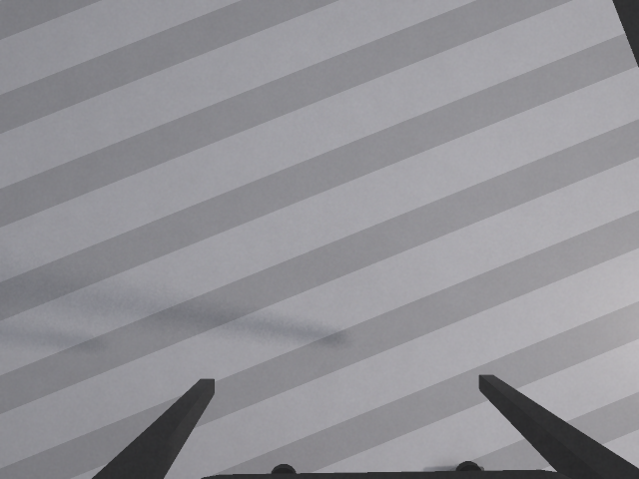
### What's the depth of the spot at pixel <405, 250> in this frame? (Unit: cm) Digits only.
18

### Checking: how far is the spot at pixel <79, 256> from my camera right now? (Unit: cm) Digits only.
17.8

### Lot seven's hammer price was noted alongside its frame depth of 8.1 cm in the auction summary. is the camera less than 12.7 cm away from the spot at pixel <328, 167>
no

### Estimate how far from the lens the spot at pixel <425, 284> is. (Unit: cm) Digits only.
18

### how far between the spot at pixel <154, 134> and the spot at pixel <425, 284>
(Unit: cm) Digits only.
14.1

